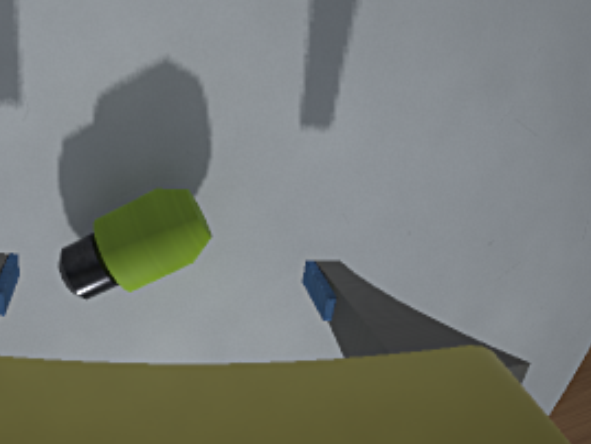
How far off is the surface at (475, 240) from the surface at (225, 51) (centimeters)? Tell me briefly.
About 10cm.

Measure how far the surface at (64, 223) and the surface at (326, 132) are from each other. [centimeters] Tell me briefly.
Approximately 8cm.

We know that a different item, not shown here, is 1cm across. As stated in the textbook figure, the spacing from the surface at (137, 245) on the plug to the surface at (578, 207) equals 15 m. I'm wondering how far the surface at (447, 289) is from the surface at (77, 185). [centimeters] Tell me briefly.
The distance is about 12cm.

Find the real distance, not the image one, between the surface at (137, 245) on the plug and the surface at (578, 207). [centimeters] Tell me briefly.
15 m can't be right. It looks like about 15cm.

